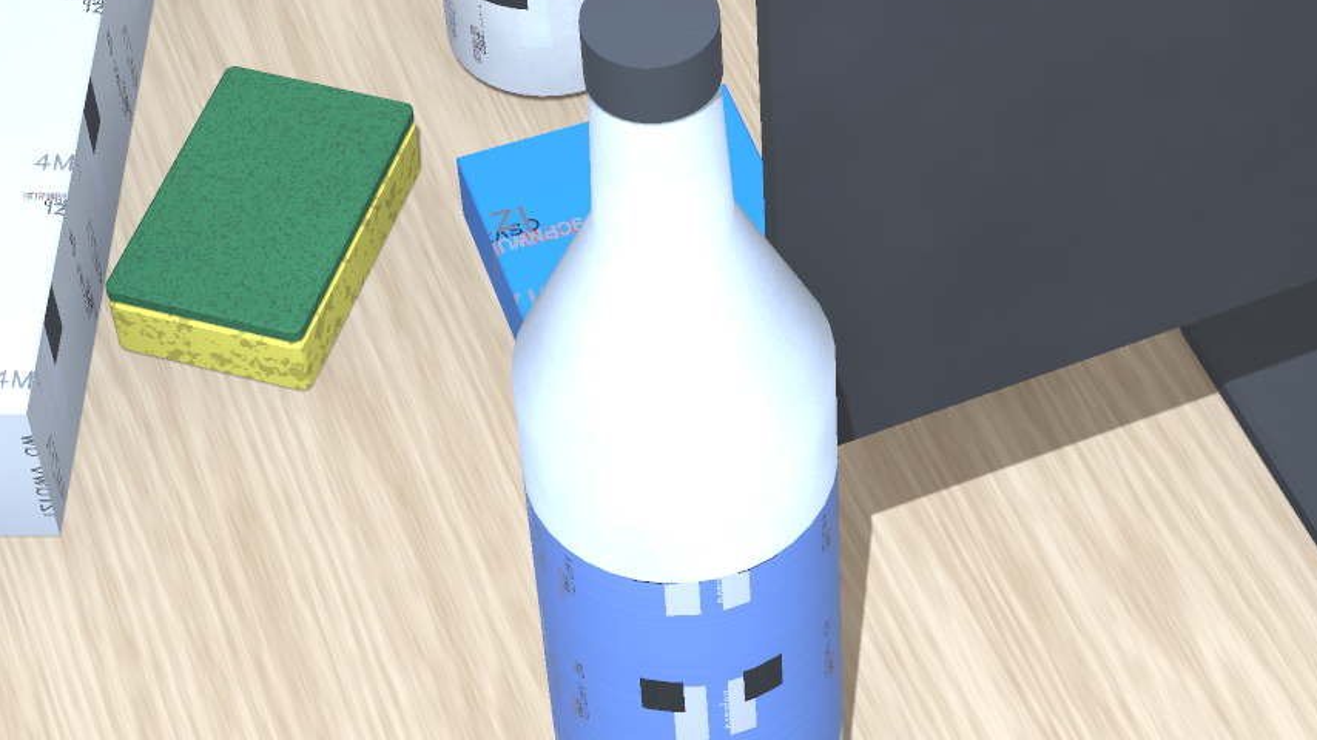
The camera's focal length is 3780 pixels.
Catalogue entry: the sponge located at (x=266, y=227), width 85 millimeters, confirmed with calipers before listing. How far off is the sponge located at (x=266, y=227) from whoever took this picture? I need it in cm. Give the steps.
Real span ≈ 8.5 cm (given)
Edge pixels: (166, 176), (366, 276)
Span in the image = √((366 − 166)² + (276 − 176)²) = 224 px
Depth = focal length × real span / span in the image = 3780 × 8.5 / 224 = 143.4 cm
